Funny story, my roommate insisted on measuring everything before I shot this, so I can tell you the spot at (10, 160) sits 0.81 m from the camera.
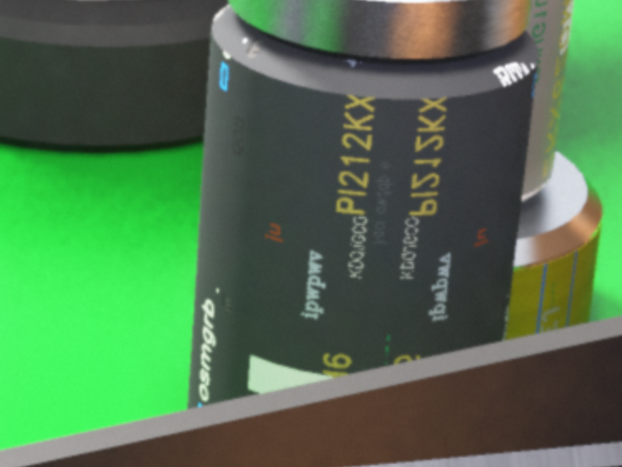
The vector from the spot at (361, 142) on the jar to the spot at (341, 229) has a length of 0.02 m.
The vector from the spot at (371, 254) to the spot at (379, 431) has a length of 0.087 m.
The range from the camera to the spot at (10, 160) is 0.81 m.
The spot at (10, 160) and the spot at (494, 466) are 0.39 m apart.
